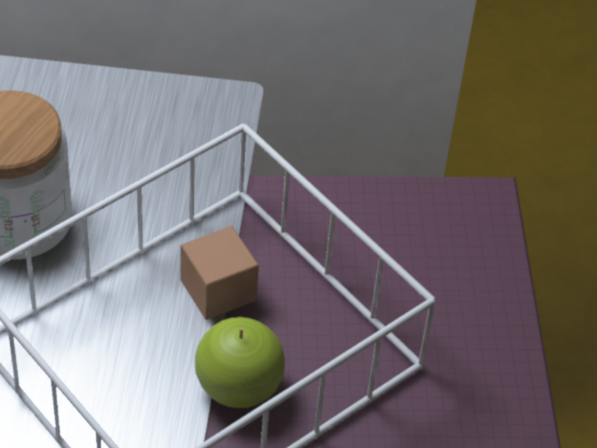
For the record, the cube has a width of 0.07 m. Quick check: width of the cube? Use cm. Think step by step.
Actual size ≈ 7.0 cm (from the question)
There's nothing to calculate: the width is 7.0 cm.
